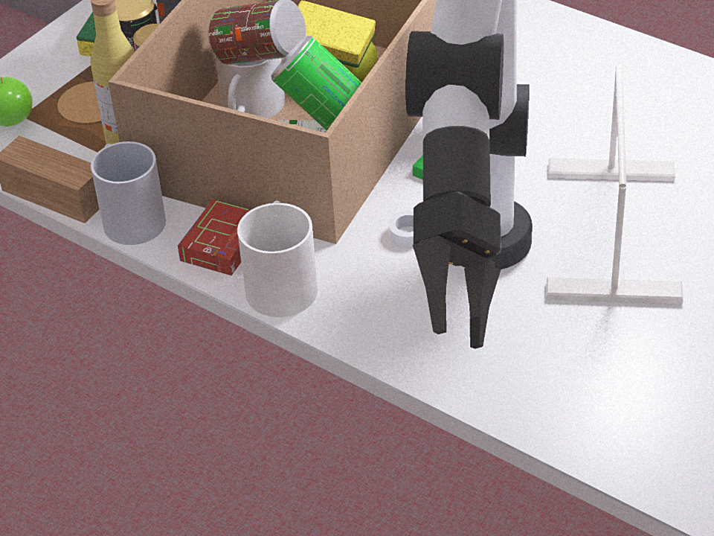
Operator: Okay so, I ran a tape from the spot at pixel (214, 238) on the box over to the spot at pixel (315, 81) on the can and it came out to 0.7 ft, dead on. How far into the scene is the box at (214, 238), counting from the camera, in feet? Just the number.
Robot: 6.2
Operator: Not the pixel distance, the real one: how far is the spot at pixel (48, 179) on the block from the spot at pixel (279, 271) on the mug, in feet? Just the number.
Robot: 1.1
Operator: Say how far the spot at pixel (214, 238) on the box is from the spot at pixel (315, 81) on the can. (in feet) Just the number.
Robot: 0.7
